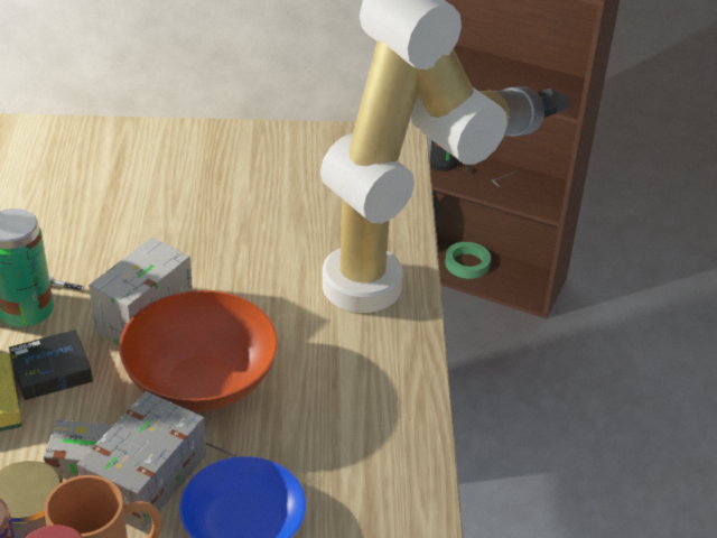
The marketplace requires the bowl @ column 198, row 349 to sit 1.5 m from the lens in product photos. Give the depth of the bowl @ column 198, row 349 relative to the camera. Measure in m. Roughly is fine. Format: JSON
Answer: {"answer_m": 1.6}
